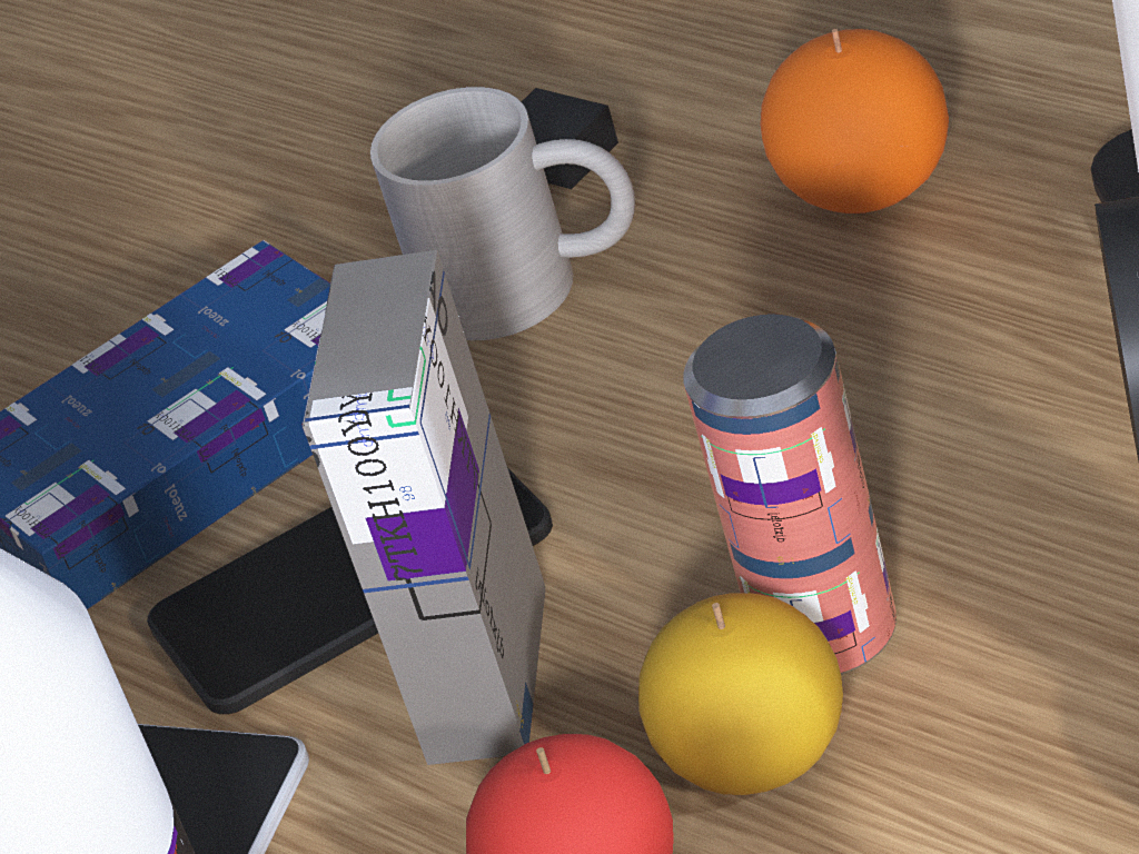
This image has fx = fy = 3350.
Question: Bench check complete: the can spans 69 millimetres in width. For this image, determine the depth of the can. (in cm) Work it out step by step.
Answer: Real size ≈ 6.9 cm (your figure)
Edges: (720, 515), (864, 476)
Size in the image = √((864 - 720)² + (515 - 476)²) = 149 px
Distance = focal length · real size / size in the image = 3350 · 6.9 / 149 = 155.1 cm
